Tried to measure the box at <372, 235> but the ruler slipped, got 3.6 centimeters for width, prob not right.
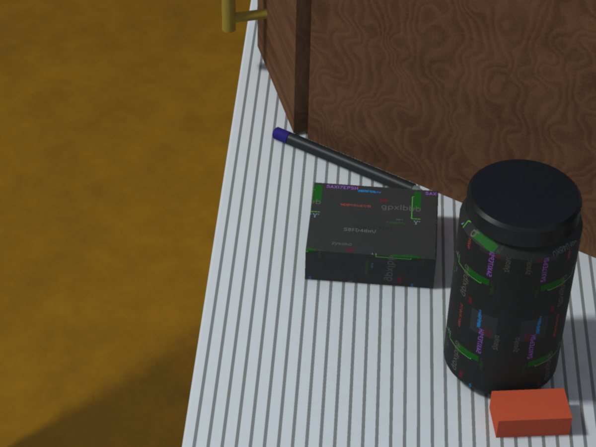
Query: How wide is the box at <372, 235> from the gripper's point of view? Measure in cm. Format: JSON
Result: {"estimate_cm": 8.8}
